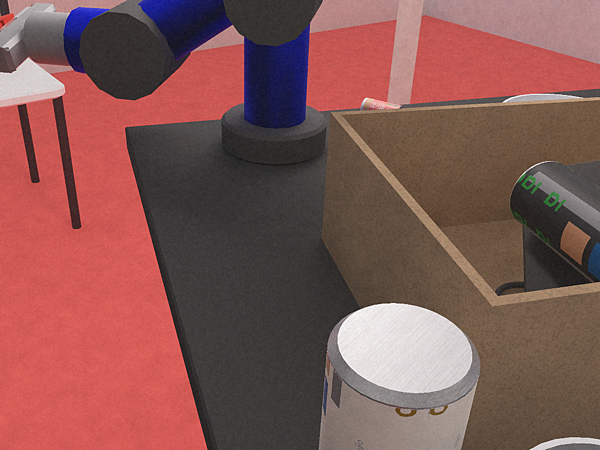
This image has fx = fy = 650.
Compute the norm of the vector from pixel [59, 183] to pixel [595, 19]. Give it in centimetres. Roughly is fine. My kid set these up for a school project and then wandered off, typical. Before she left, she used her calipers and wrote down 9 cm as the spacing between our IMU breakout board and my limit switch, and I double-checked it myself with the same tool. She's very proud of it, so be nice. 323 cm.
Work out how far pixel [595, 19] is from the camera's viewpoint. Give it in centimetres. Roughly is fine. 388 cm.
